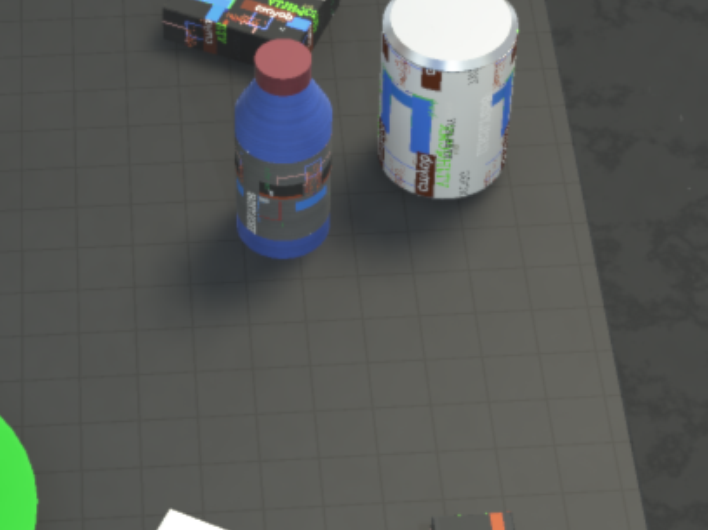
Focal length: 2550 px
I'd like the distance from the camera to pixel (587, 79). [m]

It's roughly 2.68 m from the lens.

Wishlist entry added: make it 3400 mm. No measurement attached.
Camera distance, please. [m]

Roughly 2.68 m.

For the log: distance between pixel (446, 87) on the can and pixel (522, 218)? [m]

approx 0.11 m

